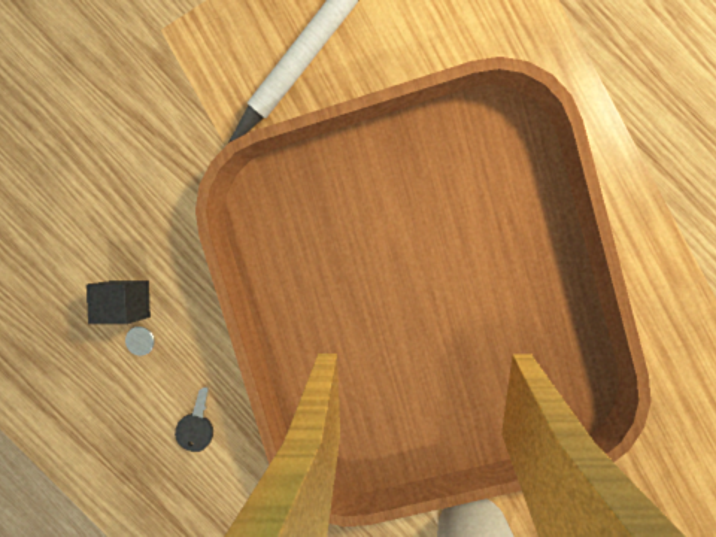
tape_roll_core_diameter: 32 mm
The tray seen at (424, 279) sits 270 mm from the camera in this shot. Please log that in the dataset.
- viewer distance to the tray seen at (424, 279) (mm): 270
